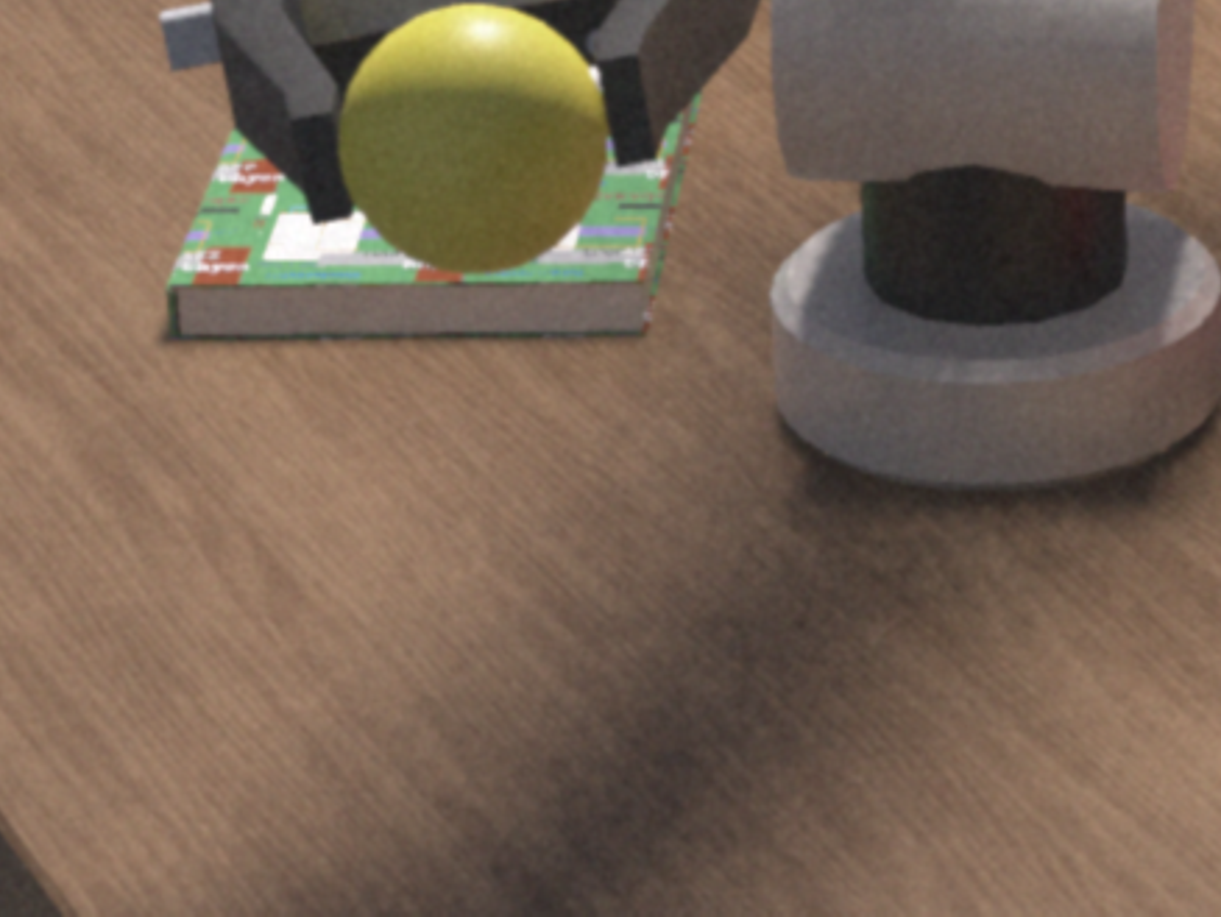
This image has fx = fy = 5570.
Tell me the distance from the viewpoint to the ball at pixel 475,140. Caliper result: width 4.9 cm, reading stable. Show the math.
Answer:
Actual size ≈ 4.9 cm (your figure)
Edge pixels: (341, 140), (606, 140)
Size in pixels = 606 - 341 = 265 px
Depth = focal length · actual size / size in pixels = 5570 · 4.9 / 265 = 103.0 cm
